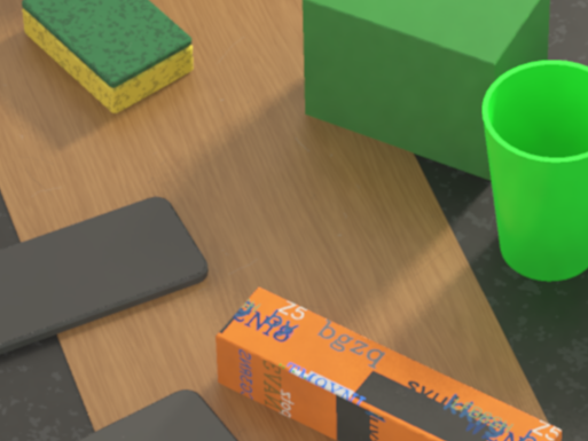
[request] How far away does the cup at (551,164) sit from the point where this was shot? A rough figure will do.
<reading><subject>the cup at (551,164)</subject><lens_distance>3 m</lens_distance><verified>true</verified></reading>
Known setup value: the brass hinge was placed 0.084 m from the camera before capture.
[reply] 3 m
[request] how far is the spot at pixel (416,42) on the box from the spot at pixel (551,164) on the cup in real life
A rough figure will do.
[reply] 0.2 m
